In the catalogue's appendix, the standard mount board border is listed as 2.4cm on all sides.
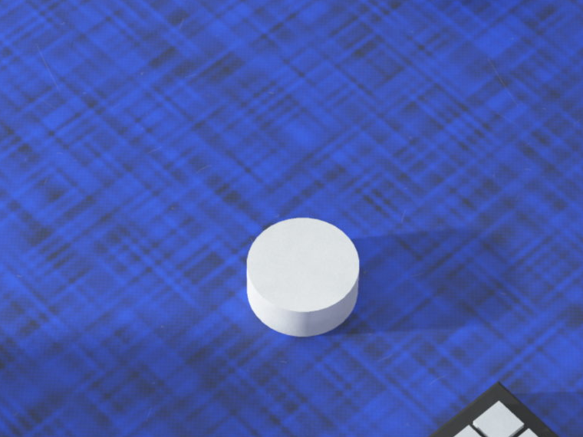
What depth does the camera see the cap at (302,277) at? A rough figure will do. 107cm.
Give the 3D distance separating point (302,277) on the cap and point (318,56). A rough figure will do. 15cm.
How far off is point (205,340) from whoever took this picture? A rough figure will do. 108cm.
